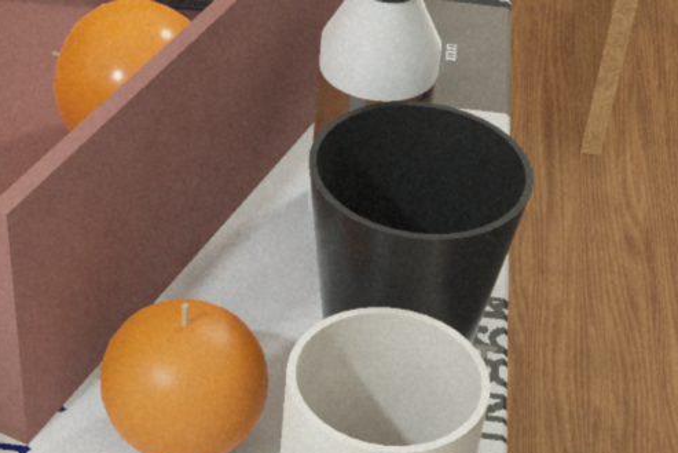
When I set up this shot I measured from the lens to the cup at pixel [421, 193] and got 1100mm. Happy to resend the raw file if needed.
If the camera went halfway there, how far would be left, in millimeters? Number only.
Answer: 550
